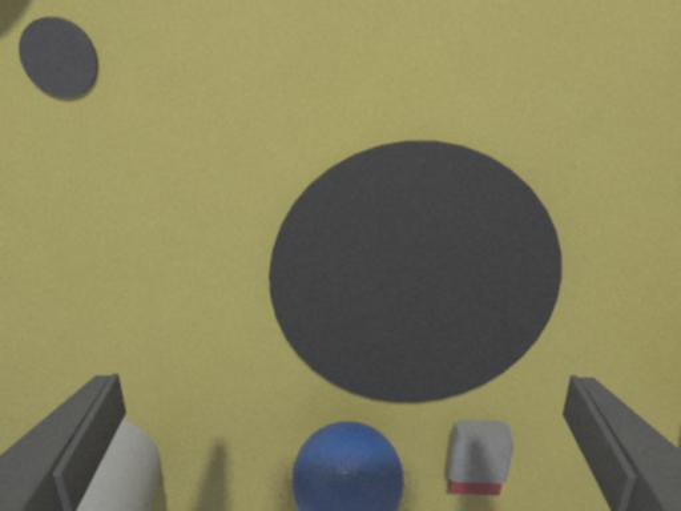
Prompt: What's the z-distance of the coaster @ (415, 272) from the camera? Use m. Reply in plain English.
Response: Somewhere near 0.2 metres.

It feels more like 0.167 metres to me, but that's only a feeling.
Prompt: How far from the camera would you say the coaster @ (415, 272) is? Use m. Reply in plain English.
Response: 0.2 metres from the camera.

